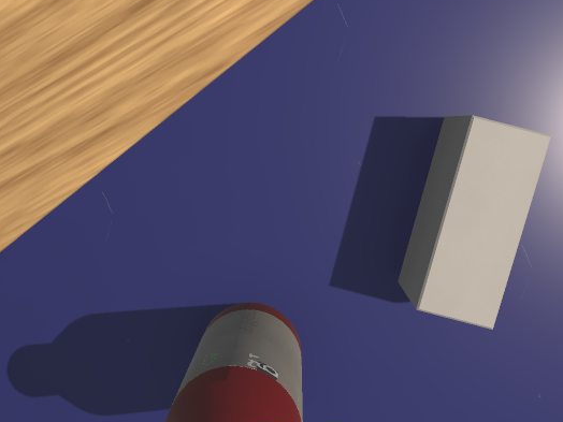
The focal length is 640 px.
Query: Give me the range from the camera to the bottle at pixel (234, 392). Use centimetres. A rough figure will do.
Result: 26 centimeters
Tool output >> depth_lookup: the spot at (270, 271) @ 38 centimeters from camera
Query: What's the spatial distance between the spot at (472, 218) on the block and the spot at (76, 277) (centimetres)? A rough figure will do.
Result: 23 centimeters
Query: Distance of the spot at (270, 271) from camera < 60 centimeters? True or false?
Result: true
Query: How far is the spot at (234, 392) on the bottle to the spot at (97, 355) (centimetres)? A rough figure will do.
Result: 16 centimeters
